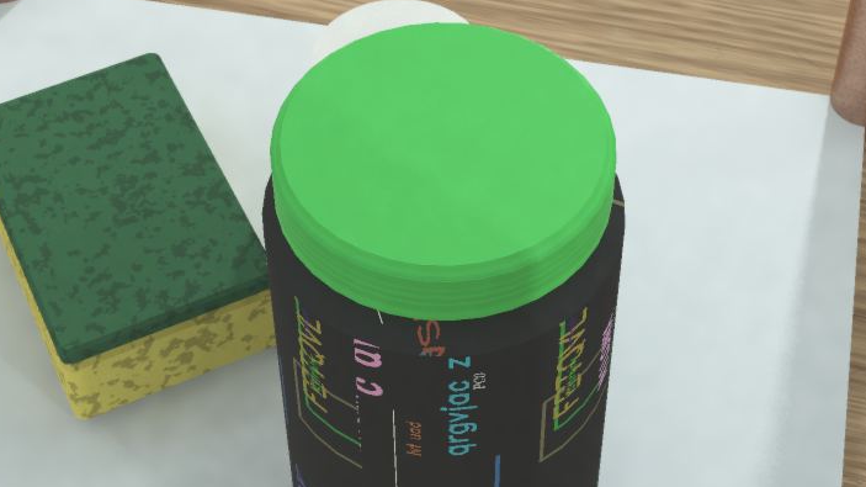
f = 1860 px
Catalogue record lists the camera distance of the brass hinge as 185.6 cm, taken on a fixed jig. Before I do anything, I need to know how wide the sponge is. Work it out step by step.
Depth ≈ 47.1 cm
Endpoints: (16, 273), (229, 185)
Size in pixels = √((229 − 16)² + (273 − 185)²) = 230 px
Actual size = depth × size in pixels / focal length = 47.1 × 230 / 1860 = 5.8 cm
